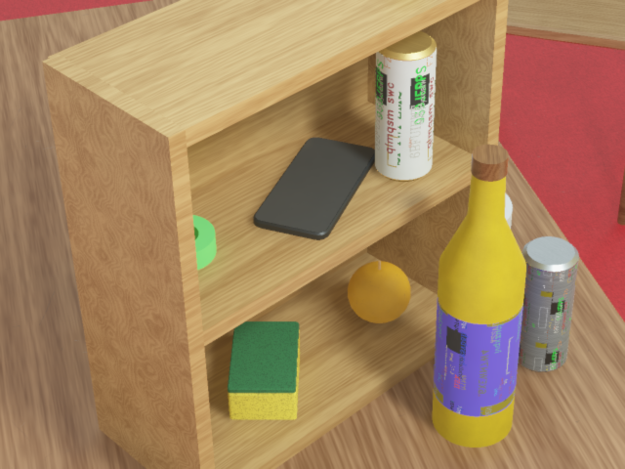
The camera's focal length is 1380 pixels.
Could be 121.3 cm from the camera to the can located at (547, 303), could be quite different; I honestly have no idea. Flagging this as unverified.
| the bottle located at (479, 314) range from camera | 118.8 cm. |
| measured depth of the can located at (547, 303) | 130.7 cm. |
